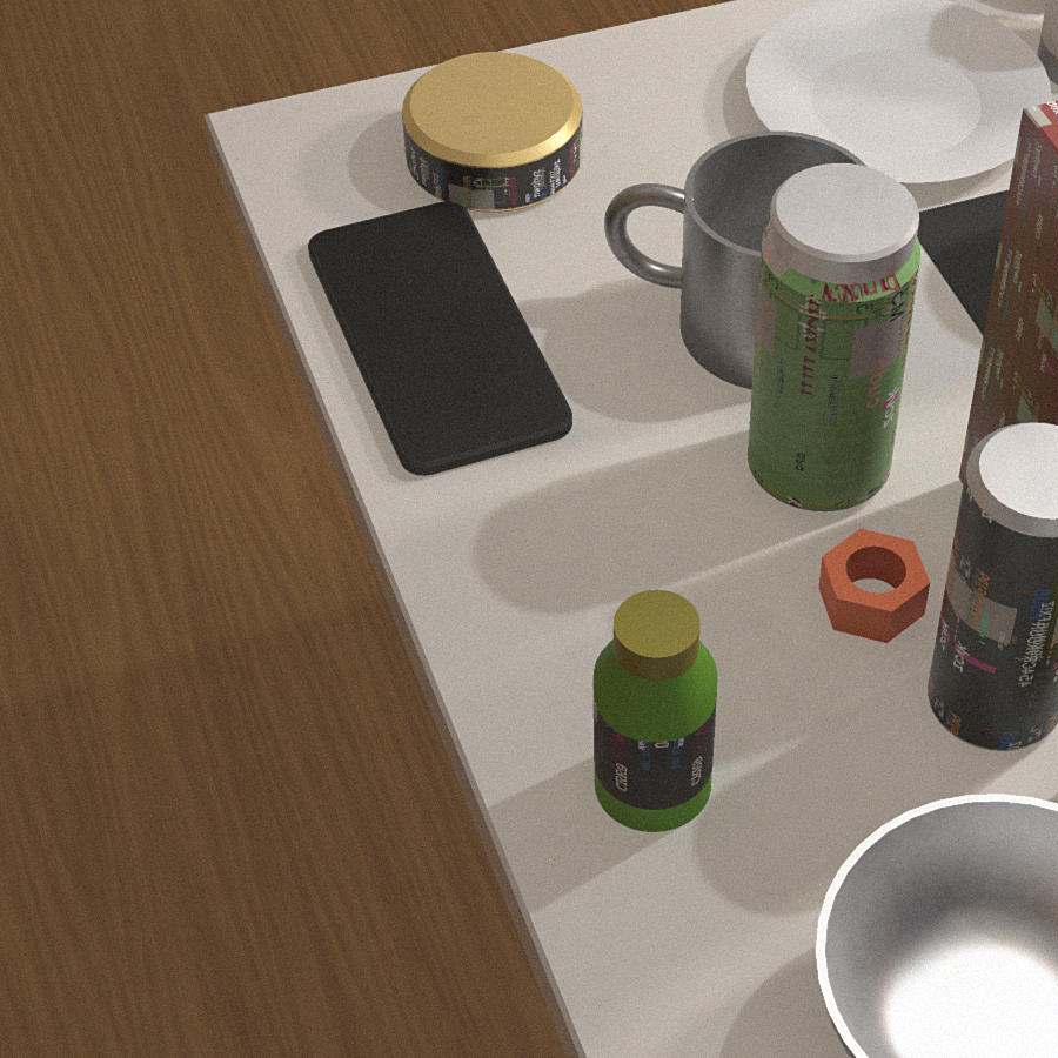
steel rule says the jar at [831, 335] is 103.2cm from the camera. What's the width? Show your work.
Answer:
Distance from the camera: about 103.2 cm (as stated)
Edges: (756, 332), (908, 342)
Size in pixels = sqrt((908 - 756)^2 + (342 - 332)^2) = 152 px
Focal length: about 2230 px
Physical size = distance from the camera * size in pixels / focal length = 103.2 * 152 / 2230 = 7.0 cm
